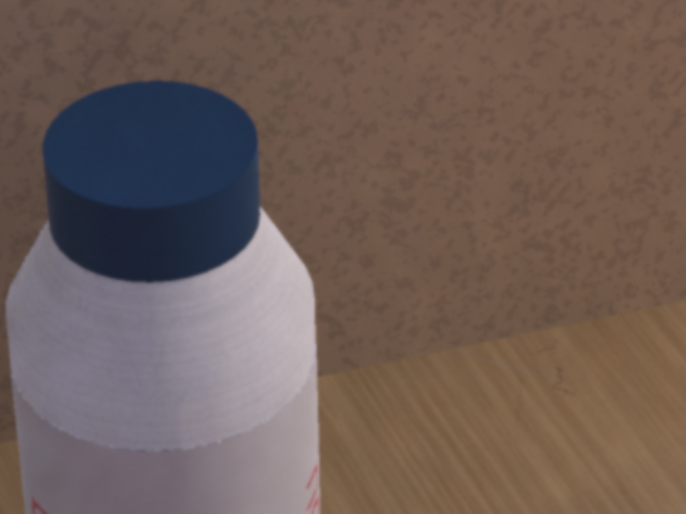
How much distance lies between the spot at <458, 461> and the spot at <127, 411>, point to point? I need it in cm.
10 centimeters
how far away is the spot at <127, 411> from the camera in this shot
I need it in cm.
45 centimeters
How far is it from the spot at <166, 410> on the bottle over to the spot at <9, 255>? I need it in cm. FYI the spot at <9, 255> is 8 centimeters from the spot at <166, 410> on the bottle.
8 centimeters
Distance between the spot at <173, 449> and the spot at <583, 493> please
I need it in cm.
10 centimeters
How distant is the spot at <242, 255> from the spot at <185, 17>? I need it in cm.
7 centimeters
